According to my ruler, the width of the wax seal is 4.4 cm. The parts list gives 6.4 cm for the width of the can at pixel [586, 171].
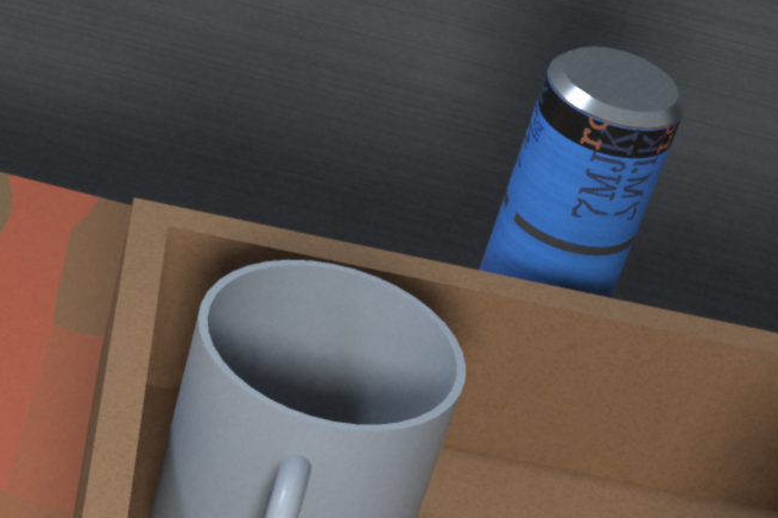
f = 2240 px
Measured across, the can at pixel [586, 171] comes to 6.4 cm.
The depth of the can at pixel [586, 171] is 102.5 cm.
